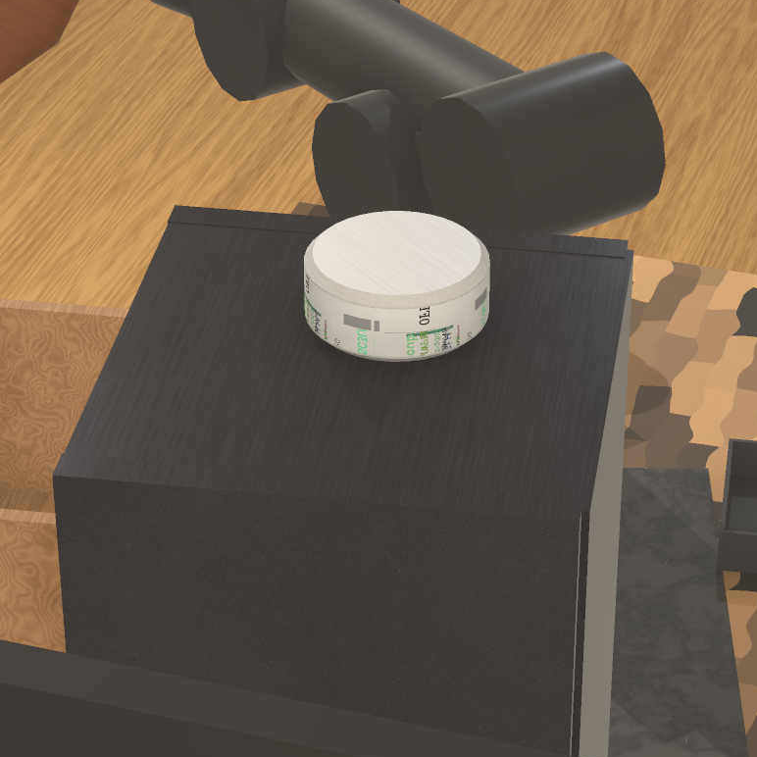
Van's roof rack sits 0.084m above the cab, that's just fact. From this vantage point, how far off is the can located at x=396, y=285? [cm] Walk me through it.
True size ≈ 8.3 cm
Edge pixels: (304, 286), (488, 286)
Size in pixels = 488 - 304 = 184 px
Focal length ≈ 2850 px
Distance from the camera = focal length × true size / size in pixels = 2850 × 8.3 / 184 = 128.6 cm
